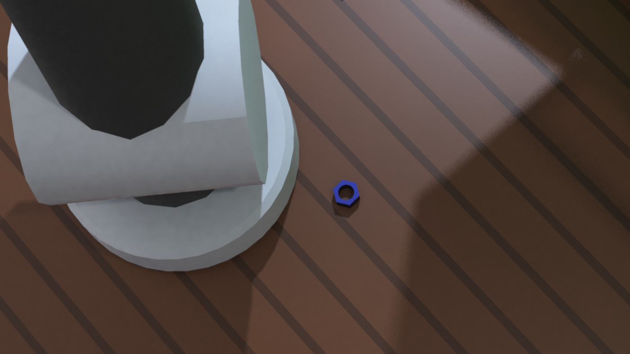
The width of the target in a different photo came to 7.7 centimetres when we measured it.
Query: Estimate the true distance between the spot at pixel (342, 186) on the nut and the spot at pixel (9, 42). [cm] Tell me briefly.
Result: approx 21 centimetres
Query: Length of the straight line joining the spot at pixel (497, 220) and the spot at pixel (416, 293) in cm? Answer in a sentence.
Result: I'd say 6 centimetres.
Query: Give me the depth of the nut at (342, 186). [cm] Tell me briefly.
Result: 81 centimetres.
